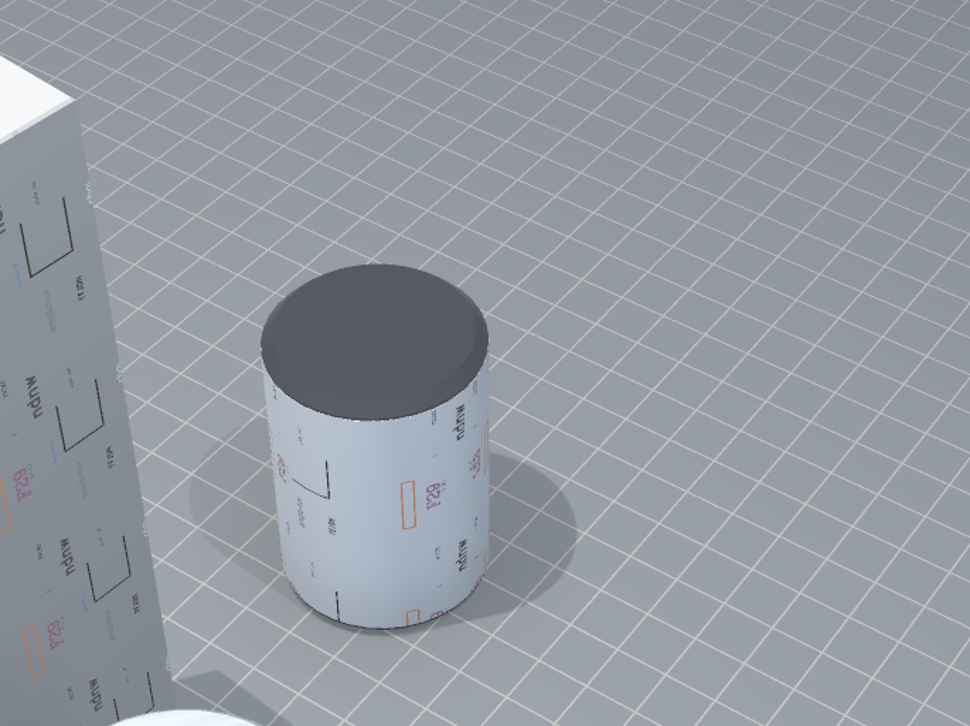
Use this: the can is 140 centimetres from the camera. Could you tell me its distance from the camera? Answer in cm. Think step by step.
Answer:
Depth ≈ 140.0 cm (from the question)
Answer: 140.0 cm
